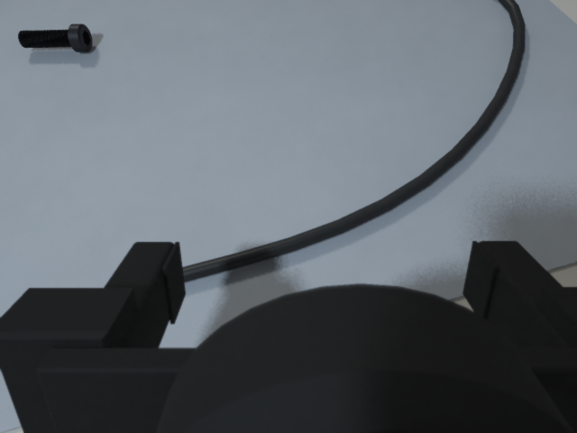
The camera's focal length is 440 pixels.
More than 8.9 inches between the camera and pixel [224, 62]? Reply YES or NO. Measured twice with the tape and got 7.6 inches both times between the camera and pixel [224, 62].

NO

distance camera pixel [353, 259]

5.3 inches

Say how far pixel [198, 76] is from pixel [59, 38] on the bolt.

2.7 inches

